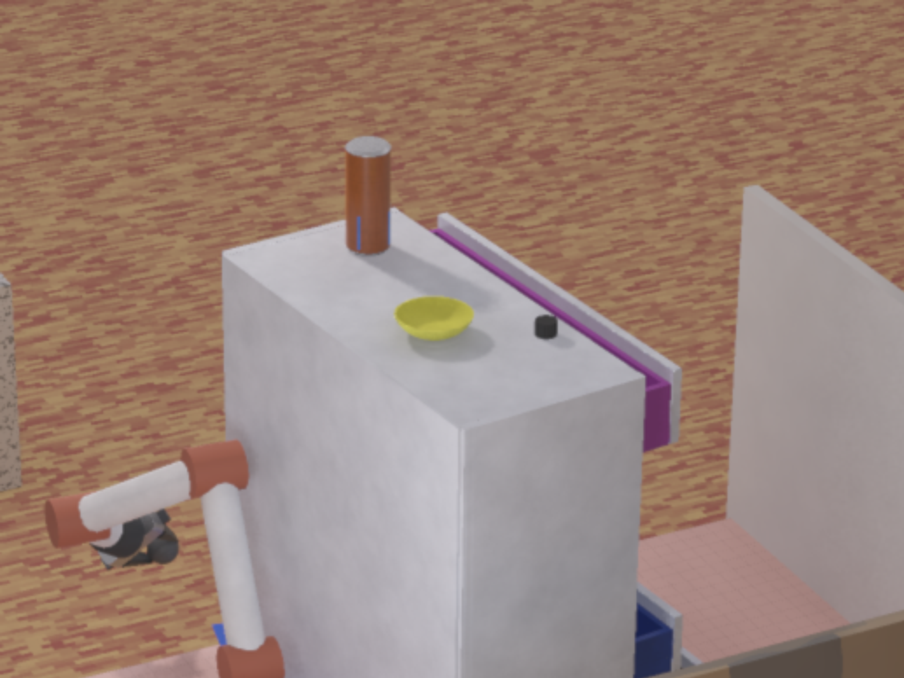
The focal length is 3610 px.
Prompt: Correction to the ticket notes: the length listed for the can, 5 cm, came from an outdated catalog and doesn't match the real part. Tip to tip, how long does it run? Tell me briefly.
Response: It measures roughly 14 cm.

